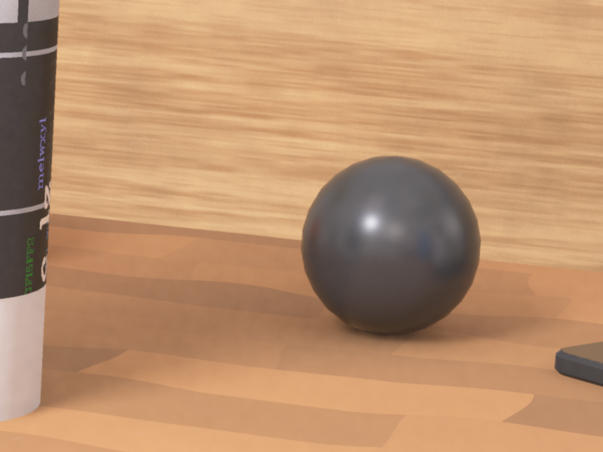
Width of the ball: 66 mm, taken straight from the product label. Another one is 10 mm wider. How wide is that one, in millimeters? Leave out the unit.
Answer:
76
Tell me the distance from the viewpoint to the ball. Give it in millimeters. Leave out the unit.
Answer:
1052
